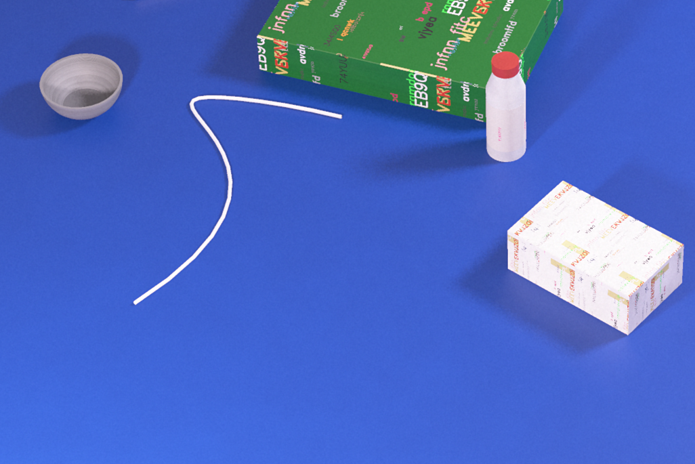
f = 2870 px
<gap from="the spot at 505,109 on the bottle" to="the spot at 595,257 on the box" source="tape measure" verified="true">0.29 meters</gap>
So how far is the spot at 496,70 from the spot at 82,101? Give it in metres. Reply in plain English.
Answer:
It comes to 0.63 meters.
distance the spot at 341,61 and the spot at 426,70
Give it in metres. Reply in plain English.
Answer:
0.13 meters
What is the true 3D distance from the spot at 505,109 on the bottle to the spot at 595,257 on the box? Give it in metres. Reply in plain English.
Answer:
From what you told me, 0.29 meters.
